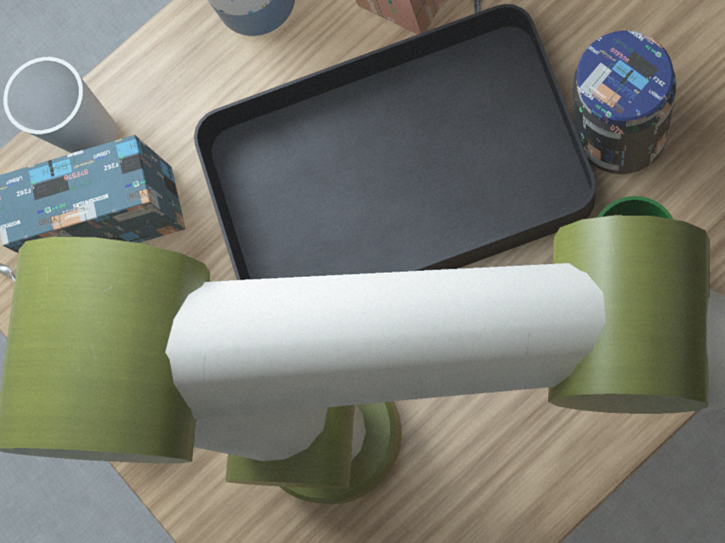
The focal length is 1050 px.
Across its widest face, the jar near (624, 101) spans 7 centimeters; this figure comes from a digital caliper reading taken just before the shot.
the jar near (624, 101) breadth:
7 centimeters
